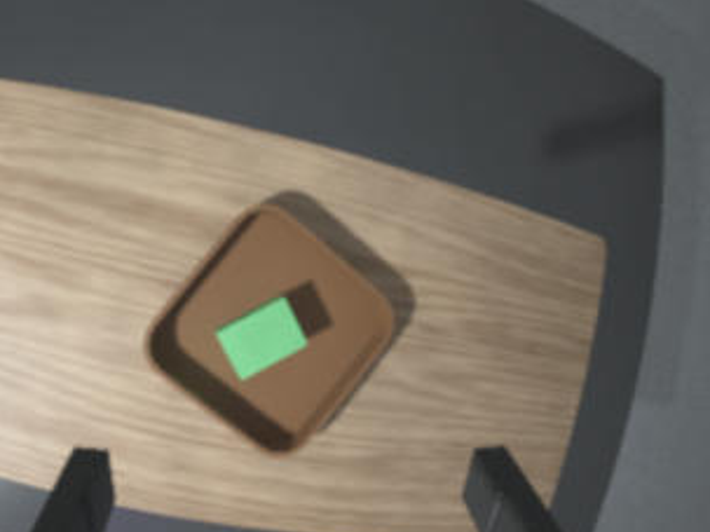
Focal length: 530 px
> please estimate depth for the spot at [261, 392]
It's roughly 361 mm from the lens.
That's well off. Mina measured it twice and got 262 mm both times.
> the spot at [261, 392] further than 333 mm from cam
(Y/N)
N
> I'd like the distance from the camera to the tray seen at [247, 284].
That's 261 mm.
